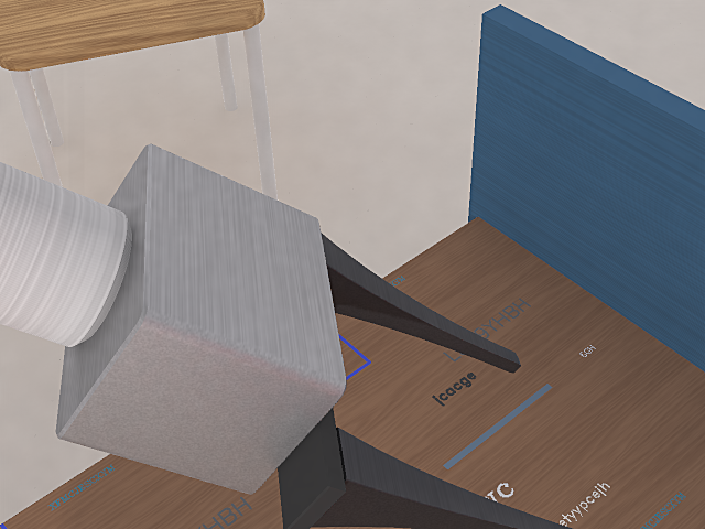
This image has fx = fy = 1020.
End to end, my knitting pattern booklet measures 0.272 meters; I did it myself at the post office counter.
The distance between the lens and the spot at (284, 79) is 2.327 meters.
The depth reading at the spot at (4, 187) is 0.268 meters.
